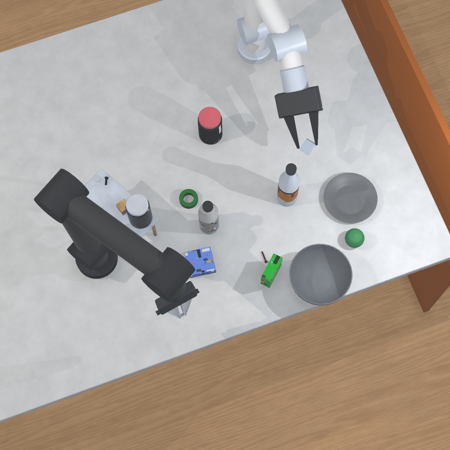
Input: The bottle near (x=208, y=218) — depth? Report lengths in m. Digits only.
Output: 2.67
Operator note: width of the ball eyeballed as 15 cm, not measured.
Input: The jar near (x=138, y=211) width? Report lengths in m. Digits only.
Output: 0.06
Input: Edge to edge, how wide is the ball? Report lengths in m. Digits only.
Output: 0.05
